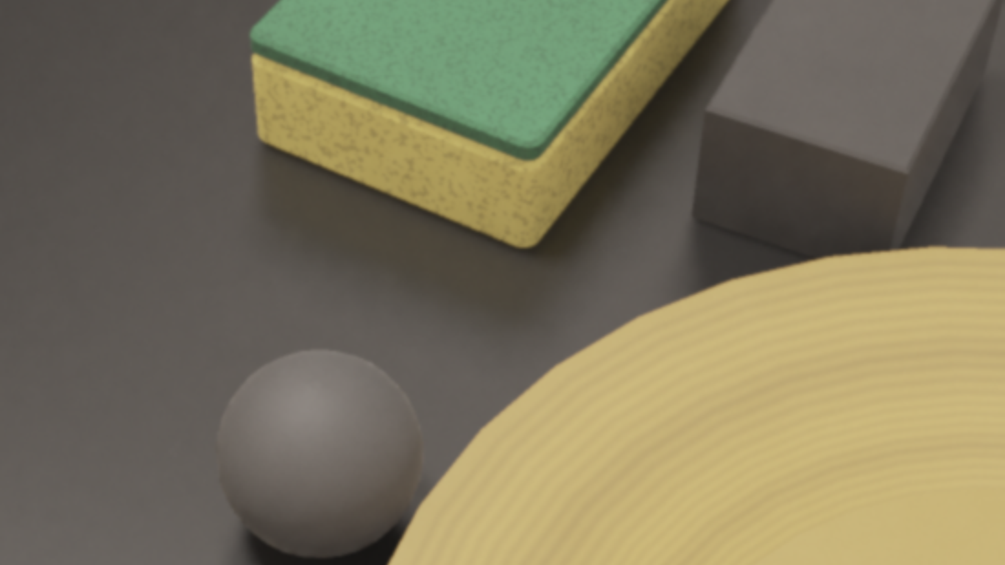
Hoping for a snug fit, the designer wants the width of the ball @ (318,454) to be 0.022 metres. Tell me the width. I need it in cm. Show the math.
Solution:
Distance ≈ 39.6 cm
Edge pixels: (227, 500), (410, 408)
Size in the image = sqrt((410 - 227)^2 + (500 - 408)^2) = 205 px
Focal length ≈ 2110 px
Actual size = distance * size in the image / focal length = 39.6 * 205 / 2110 = 3.8 cm
